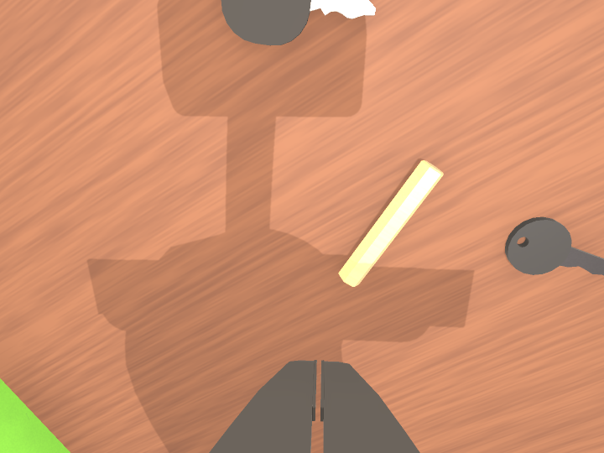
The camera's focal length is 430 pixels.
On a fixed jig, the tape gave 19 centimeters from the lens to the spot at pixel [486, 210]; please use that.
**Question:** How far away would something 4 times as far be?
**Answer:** 76 centimeters

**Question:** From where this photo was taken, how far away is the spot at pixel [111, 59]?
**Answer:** 17.5 centimeters

